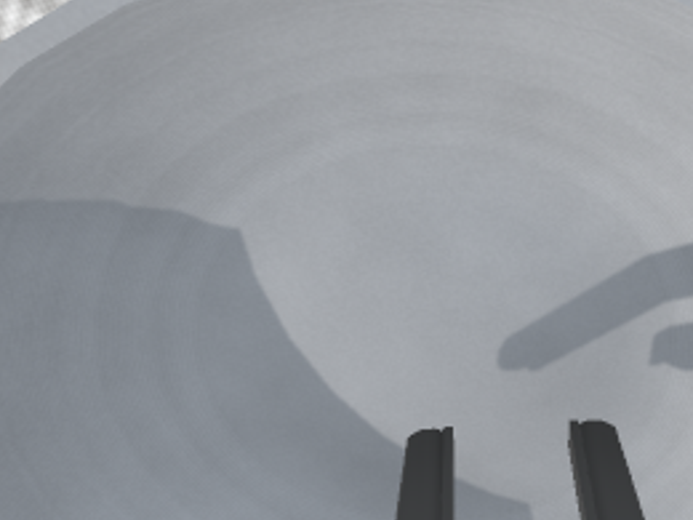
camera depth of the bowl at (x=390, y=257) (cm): 13.3
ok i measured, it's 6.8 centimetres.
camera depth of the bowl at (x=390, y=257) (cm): 6.8
